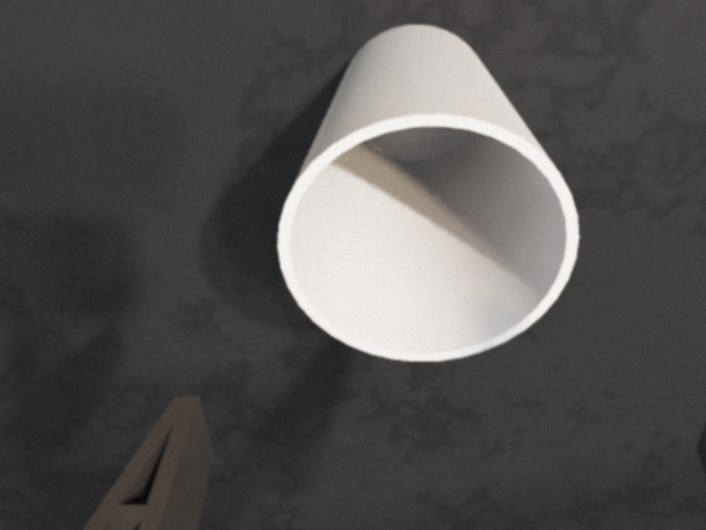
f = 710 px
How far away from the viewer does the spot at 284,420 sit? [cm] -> 40.2 centimeters
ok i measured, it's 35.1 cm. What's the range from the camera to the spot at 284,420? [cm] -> 35.1 centimeters
